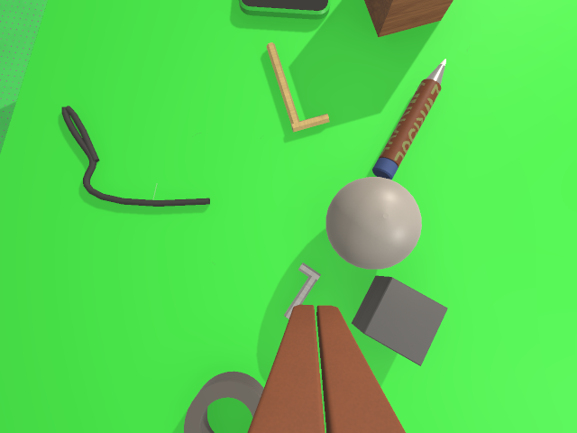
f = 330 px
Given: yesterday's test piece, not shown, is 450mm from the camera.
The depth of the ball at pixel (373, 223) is 174mm.
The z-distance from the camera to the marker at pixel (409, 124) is 226mm.
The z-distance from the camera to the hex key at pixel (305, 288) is 218mm.
